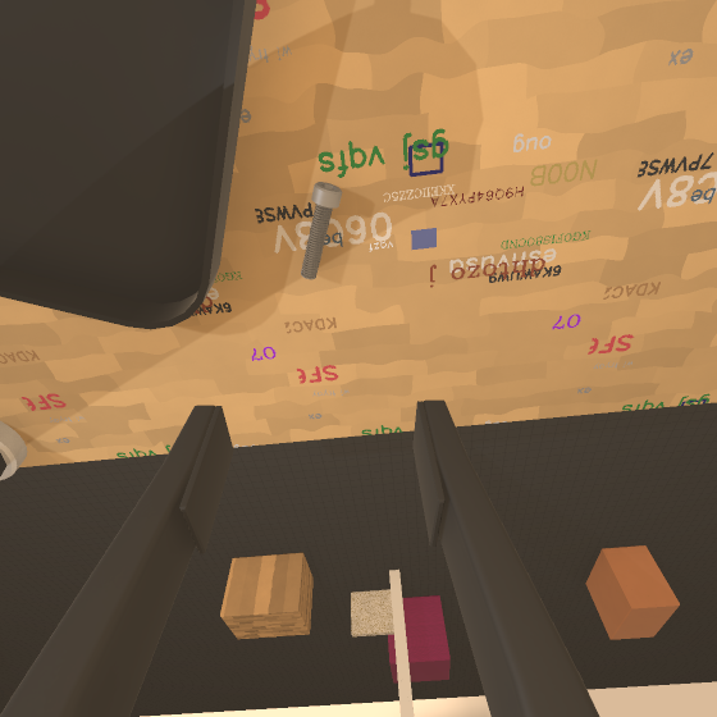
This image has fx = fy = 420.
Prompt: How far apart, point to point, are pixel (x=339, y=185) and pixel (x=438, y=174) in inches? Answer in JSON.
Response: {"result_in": 2.6}

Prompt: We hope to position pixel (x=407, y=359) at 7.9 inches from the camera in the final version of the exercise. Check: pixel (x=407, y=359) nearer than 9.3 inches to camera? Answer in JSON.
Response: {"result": false}

